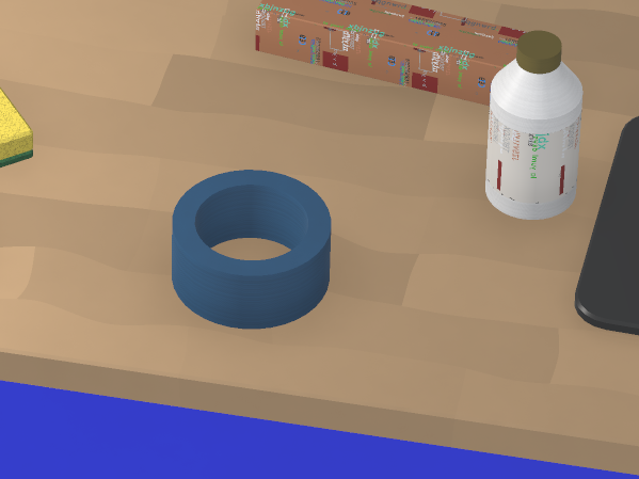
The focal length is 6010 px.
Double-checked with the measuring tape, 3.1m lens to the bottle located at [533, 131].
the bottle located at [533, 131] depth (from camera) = 3.1m
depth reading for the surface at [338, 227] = 3.1m
